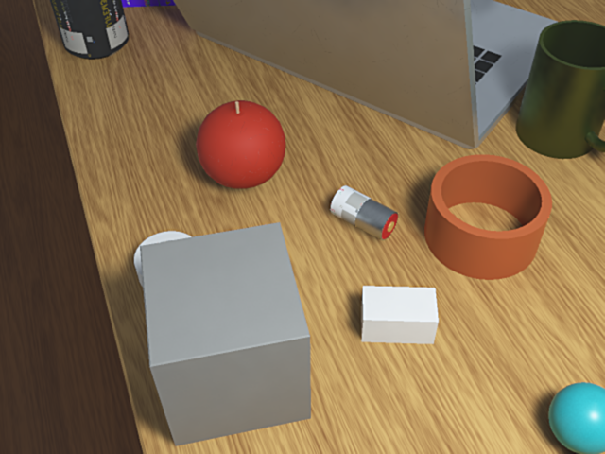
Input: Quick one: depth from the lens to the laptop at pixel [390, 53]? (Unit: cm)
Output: 58.1 cm
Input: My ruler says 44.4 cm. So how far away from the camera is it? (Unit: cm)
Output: 44.4 cm
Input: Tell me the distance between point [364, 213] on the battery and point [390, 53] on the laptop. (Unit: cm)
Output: 10.1 cm
